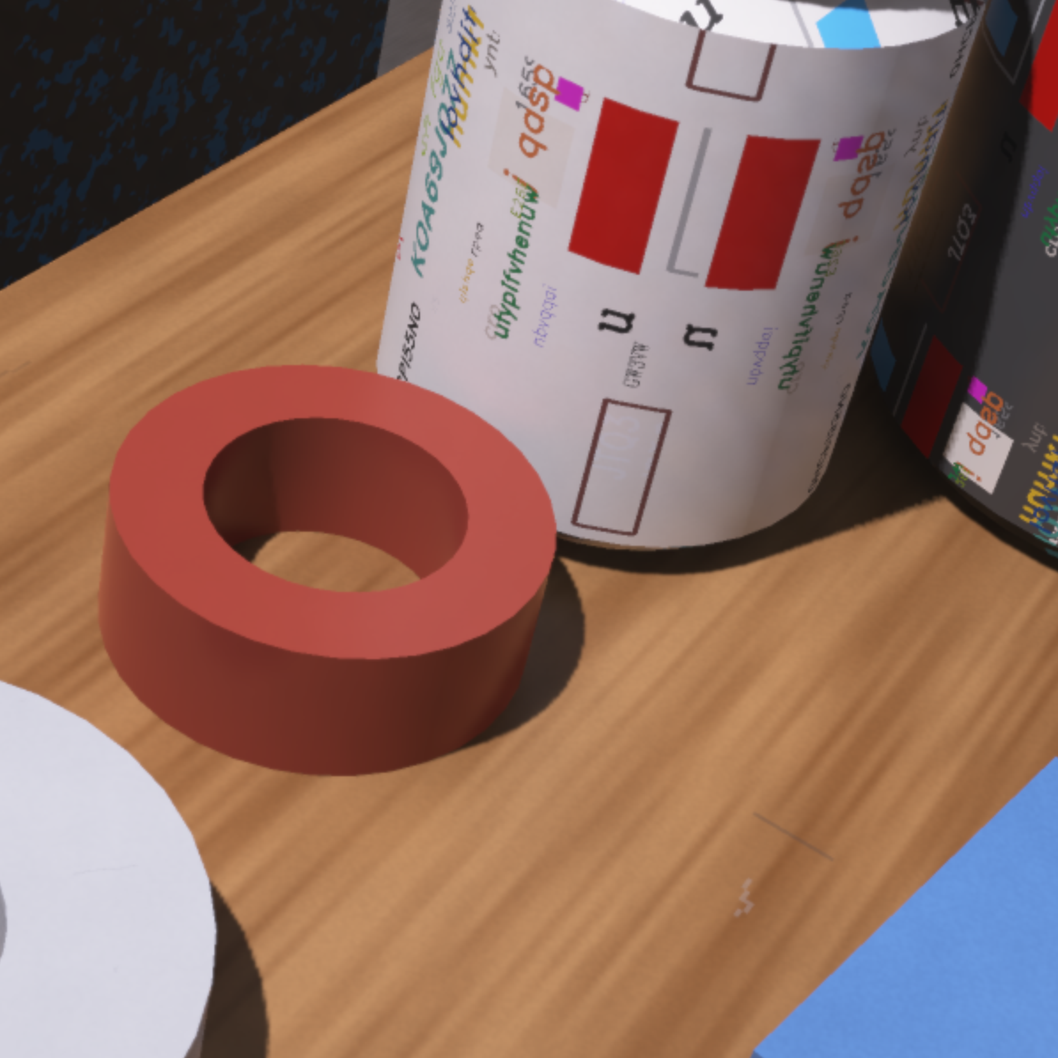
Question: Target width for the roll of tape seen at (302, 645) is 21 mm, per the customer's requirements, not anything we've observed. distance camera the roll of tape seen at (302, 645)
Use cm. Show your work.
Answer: True size ≈ 5.1 cm
Edges: (104, 537), (539, 604)
Apparent size = √((539 − 104)² + (604 − 537)²) = 440 px
Focal length ≈ 2260 px
Distance from the camera = focal length × true size ÷ apparent size = 2260 × 5.1 ÷ 440 = 26.2 cm
